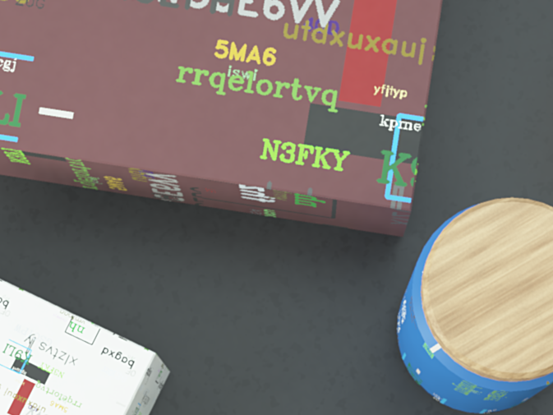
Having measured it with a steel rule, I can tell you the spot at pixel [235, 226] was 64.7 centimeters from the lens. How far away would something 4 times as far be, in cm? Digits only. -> 258.8
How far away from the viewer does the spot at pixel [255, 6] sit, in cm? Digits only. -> 61.1
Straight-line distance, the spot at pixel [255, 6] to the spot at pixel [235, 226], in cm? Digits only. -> 8.9
